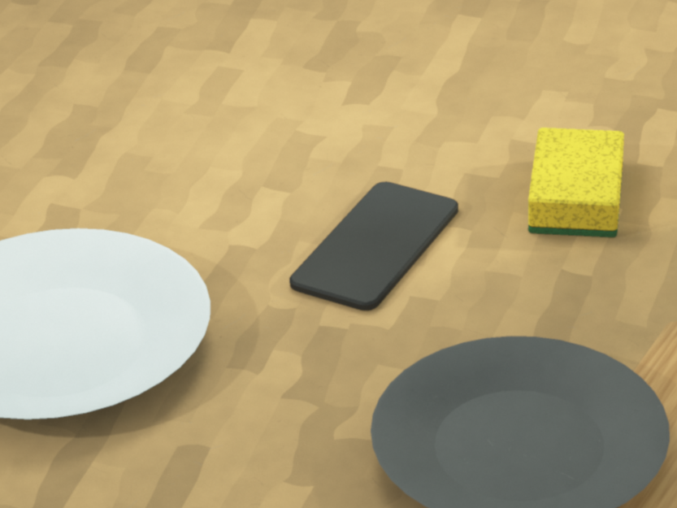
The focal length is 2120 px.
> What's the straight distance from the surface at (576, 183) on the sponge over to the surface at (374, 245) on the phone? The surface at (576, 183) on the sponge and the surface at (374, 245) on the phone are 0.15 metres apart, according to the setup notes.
0.15 metres
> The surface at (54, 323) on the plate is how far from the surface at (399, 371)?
0.24 metres
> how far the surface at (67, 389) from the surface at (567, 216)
0.37 metres
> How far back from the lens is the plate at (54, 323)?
1.43 metres
